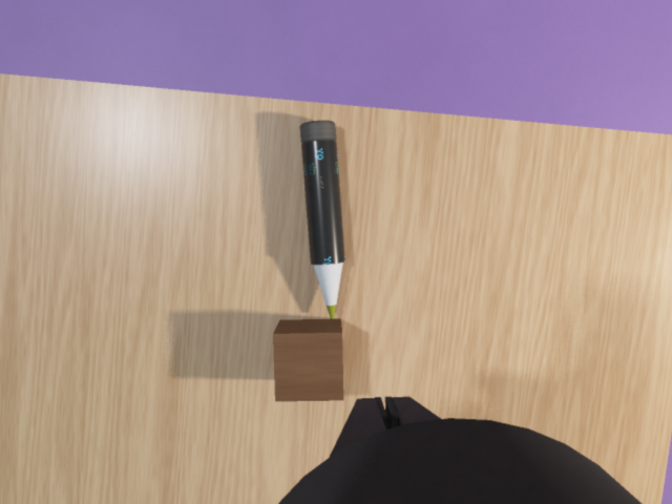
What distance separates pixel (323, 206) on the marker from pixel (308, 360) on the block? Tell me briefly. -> Just about 2.9 inches.
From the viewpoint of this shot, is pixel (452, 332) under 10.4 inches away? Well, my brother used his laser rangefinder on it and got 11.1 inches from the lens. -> no
